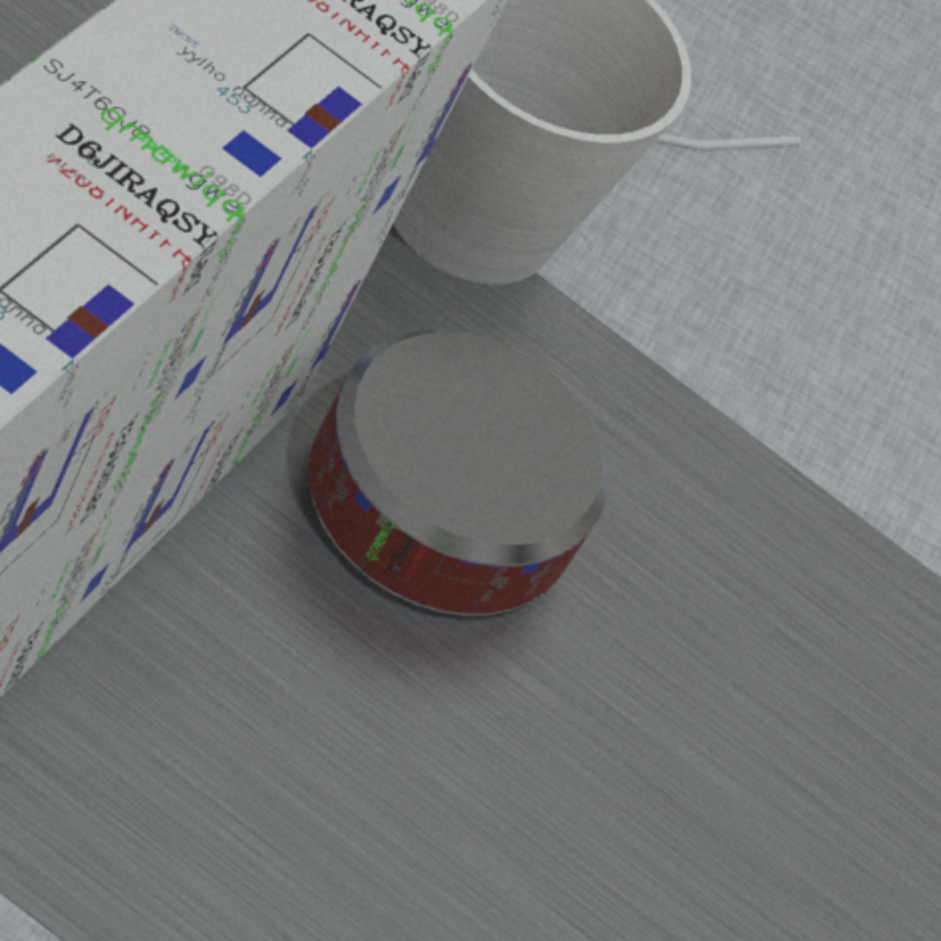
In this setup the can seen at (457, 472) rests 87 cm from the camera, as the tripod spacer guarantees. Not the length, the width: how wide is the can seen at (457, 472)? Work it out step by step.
Distance from the camera = 87.0 cm, as given
Endpoints: (335, 395), (577, 549)
Size in pixels = sqrt((577 - 335)^2 + (549 - 395)^2) = 287 px
Focal length: about 3000 px
Real size = distance from the camera * size in pixels / focal length = 87.0 * 287 / 3000 = 8.3 cm
